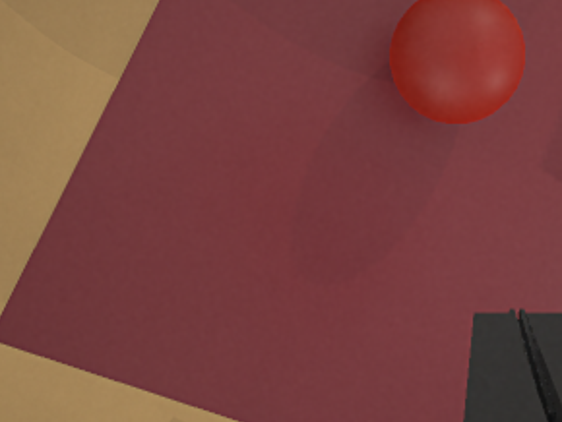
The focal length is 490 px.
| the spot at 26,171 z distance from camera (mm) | 237 |
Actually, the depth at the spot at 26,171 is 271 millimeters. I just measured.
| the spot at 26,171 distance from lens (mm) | 271 |
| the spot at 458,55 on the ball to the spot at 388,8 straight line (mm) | 74 |
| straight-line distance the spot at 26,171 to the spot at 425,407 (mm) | 239 |
